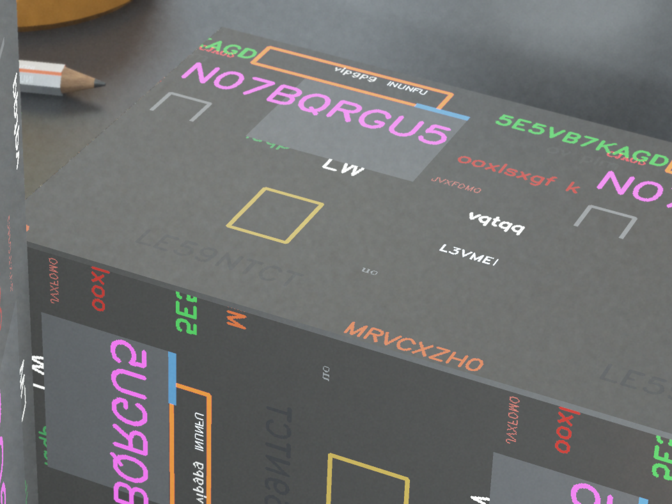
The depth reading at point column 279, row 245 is 52.7 centimeters.
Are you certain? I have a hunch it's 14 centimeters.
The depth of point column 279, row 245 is 52.7 centimeters.
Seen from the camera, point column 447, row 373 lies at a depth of 49.1 centimeters.
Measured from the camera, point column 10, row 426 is 50.7 centimeters away.
